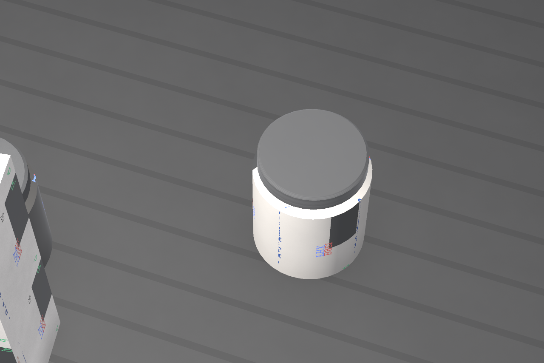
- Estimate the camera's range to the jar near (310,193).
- I'd say 0.805 m.
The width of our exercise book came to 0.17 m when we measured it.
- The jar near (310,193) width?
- It measures about 0.081 m.
